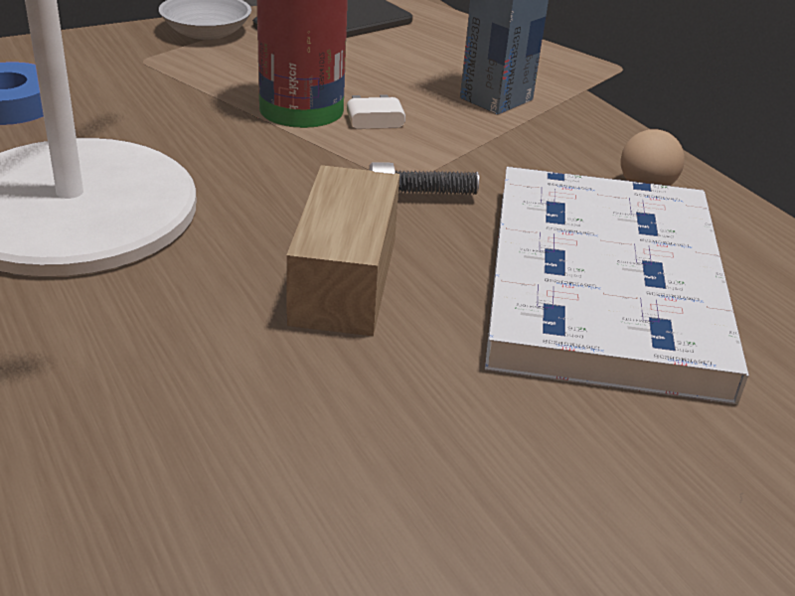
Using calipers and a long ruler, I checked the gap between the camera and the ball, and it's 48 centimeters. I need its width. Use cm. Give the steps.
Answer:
Distance from the camera = 48.0 cm (from the question)
Edges: (622, 153), (683, 160)
Size in the image = √((683 - 622)² + (160 - 153)²) = 61 px
Focal length ≈ 980 px
Real size = distance from the camera · size in the image / focal length = 48.0 · 61 / 980 = 3.0 cm
